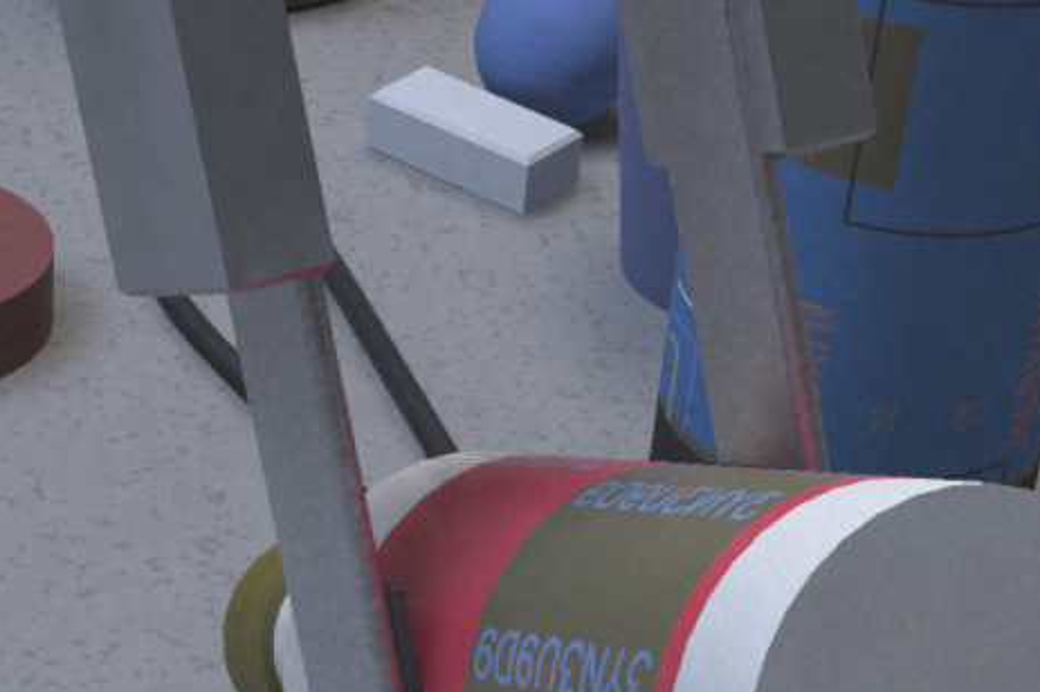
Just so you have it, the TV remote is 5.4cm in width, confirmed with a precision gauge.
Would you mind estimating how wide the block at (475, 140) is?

About 2.4cm

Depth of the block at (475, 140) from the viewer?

About 81.4cm

